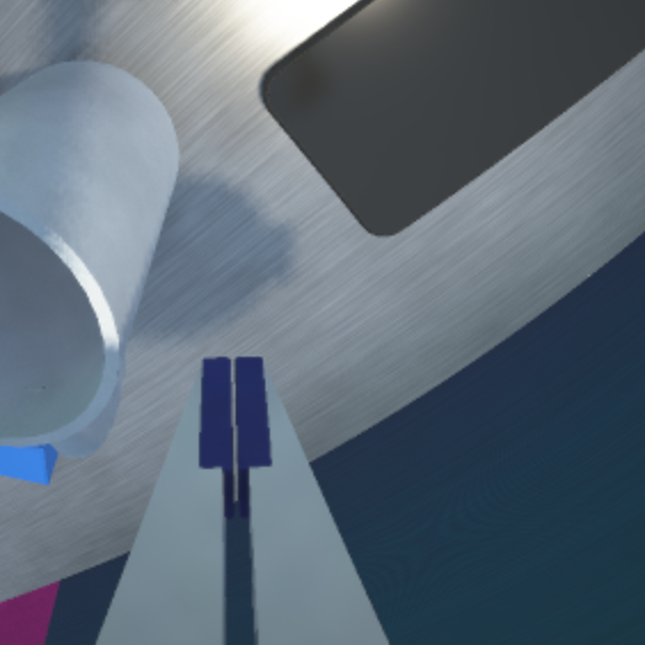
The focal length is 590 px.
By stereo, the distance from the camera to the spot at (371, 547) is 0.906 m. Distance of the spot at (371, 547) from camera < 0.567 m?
no
